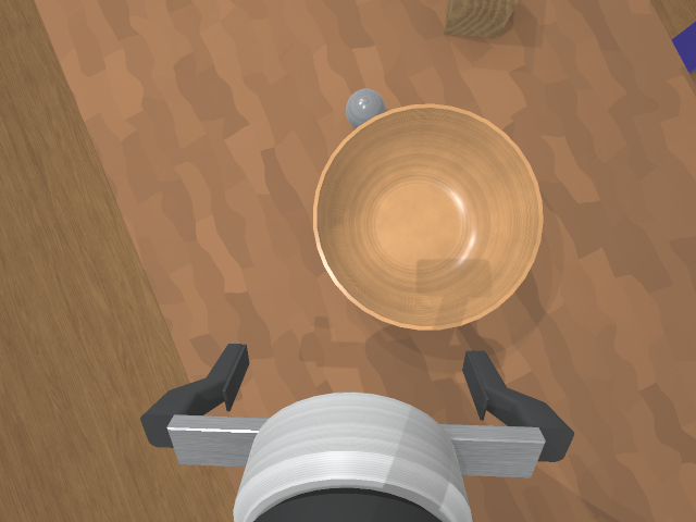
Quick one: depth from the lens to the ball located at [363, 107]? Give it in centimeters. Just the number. 28.4
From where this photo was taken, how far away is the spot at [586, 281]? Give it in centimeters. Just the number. 30.2
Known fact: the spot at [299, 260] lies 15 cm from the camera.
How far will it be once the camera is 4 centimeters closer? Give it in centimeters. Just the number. 11
